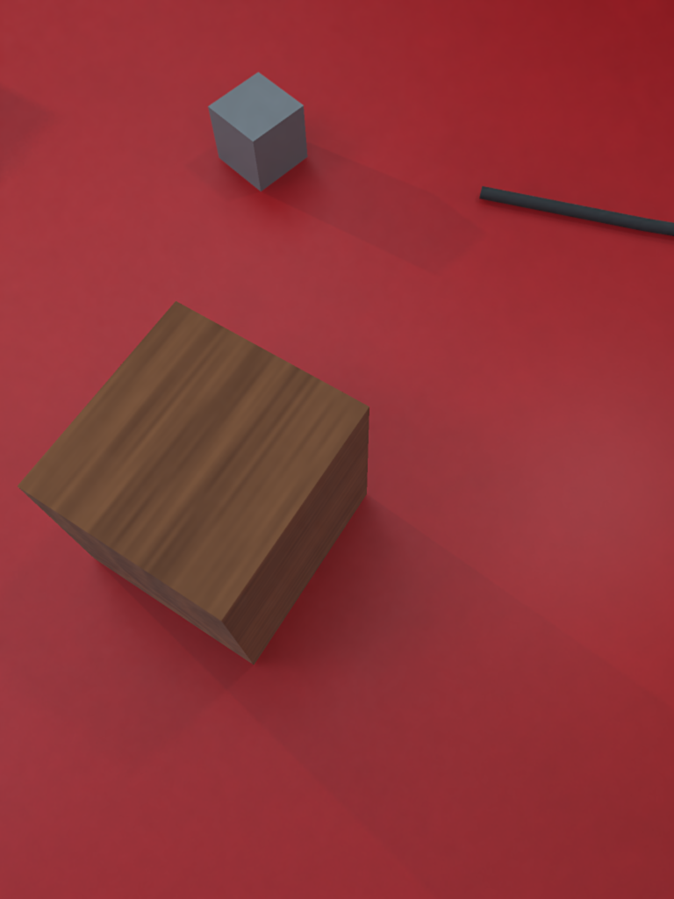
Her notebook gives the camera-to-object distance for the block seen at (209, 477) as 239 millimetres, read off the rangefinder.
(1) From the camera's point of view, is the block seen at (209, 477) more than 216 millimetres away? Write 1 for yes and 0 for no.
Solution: 1
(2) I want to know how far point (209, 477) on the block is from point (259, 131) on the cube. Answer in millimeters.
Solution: 196 millimetres
